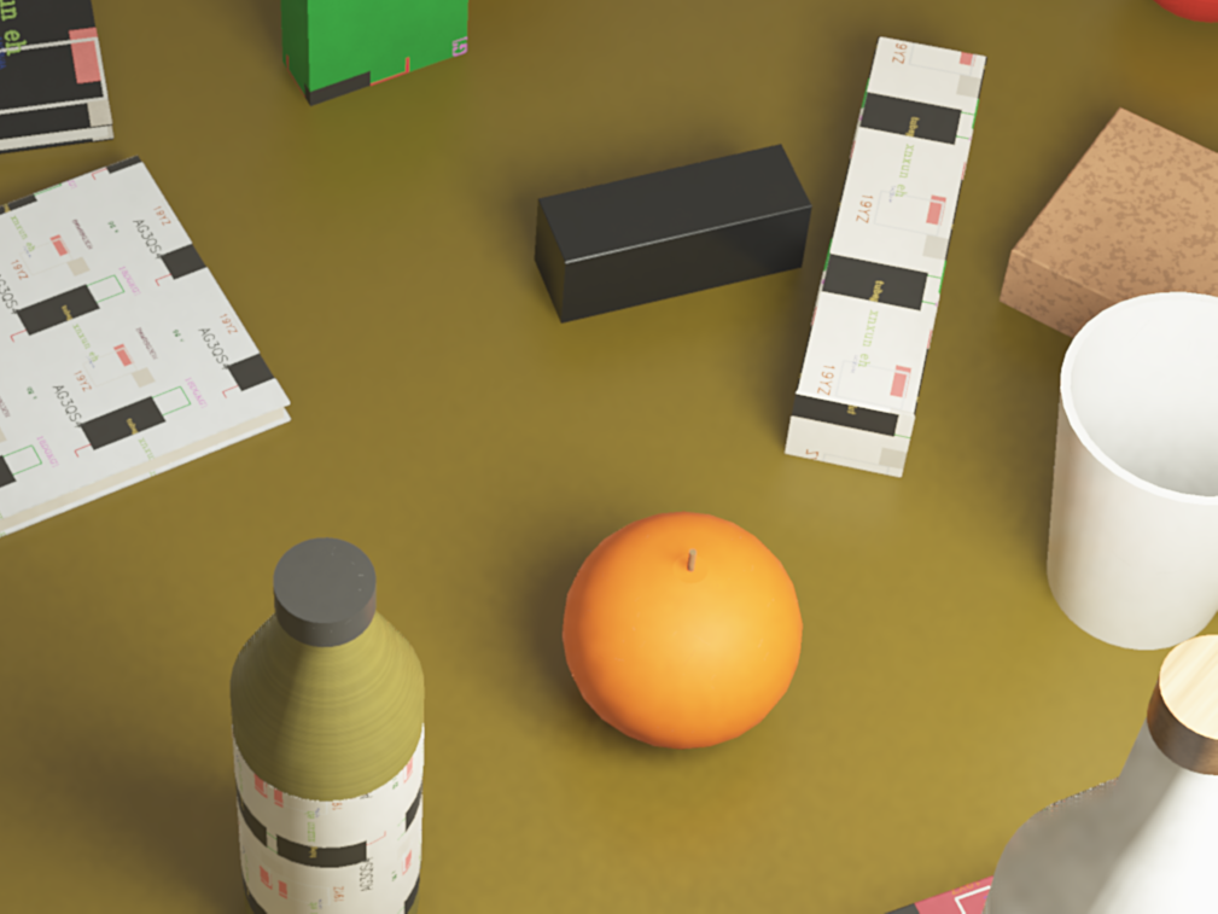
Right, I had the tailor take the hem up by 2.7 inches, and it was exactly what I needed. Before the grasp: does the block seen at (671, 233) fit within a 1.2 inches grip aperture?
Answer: nope
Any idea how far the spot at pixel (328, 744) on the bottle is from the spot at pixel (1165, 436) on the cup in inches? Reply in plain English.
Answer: The vector from the spot at pixel (328, 744) on the bottle to the spot at pixel (1165, 436) on the cup has a length of 14.4 inches.
